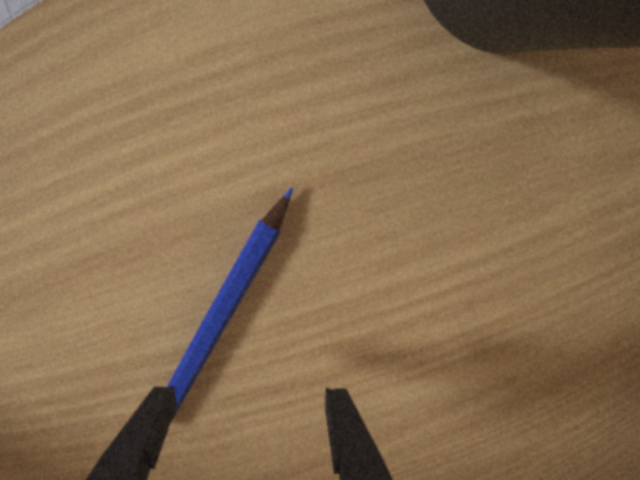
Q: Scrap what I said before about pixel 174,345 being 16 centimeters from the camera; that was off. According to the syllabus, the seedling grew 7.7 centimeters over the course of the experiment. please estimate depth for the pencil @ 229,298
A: 14.8 centimeters
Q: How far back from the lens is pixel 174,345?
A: 15.7 centimeters
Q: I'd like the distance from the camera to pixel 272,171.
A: 14.9 centimeters
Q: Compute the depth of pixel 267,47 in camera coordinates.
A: 13.9 centimeters
